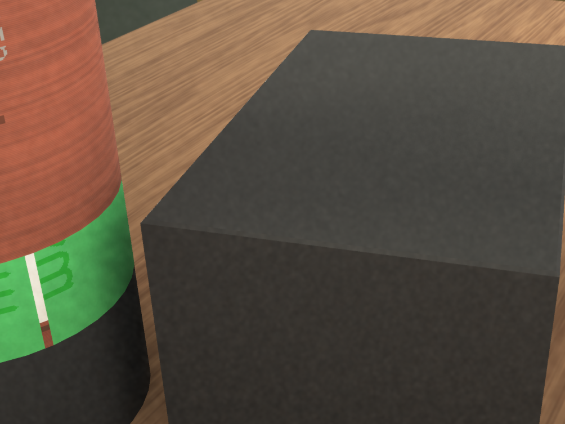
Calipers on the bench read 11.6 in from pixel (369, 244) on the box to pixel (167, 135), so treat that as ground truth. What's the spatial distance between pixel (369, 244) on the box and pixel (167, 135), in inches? 11.6 in.
